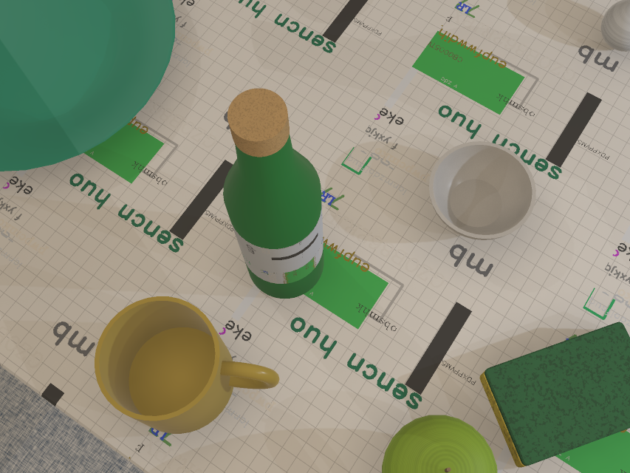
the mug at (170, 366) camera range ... 561 mm
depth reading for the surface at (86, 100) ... 642 mm
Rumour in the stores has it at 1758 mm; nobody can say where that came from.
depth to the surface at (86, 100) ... 642 mm
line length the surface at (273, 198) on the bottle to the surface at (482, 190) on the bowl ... 238 mm
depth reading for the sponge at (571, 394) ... 526 mm
